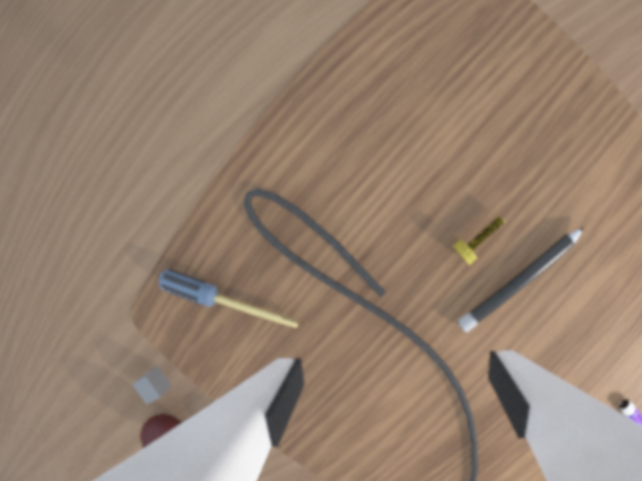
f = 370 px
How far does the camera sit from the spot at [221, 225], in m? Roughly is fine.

Approx. 0.22 meters.

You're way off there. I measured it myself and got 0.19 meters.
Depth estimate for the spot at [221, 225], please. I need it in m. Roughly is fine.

0.19 meters.

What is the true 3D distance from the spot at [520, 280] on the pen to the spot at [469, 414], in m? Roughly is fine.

Approx. 0.08 meters.

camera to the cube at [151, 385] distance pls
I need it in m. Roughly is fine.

Approx. 0.2 meters.

